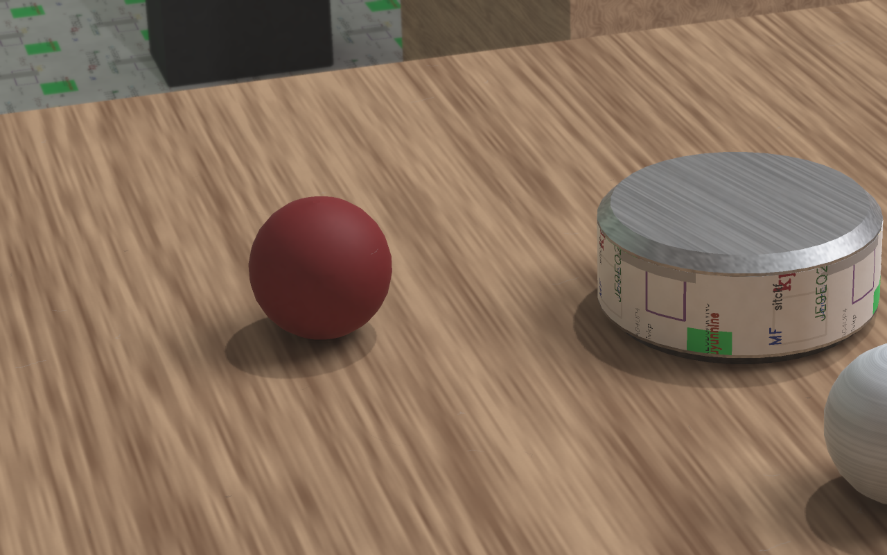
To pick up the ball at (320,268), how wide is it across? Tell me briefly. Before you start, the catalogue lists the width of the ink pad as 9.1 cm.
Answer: Approximately 4.2 cm.
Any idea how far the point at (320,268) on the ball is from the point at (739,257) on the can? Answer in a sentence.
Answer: My estimate is 12.1 cm.
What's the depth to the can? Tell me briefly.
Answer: 70.9 cm, roughly.
